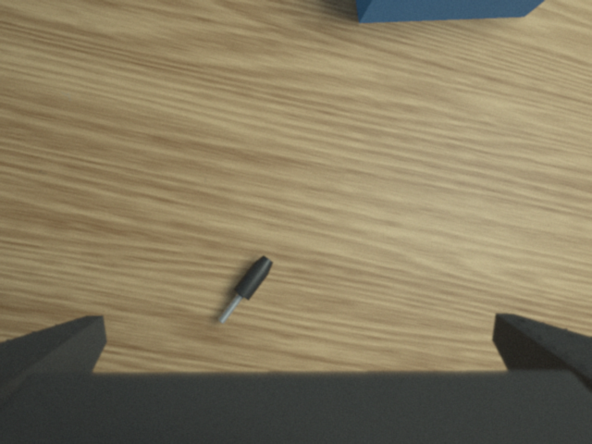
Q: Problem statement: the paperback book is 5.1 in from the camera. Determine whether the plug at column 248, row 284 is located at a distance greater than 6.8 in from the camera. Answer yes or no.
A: yes
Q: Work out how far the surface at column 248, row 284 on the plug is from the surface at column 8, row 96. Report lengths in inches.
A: about 6.3 in
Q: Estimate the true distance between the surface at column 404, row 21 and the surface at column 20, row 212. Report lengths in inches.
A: about 9.7 in
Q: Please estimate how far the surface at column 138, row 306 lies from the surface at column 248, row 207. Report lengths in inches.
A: about 3.1 in
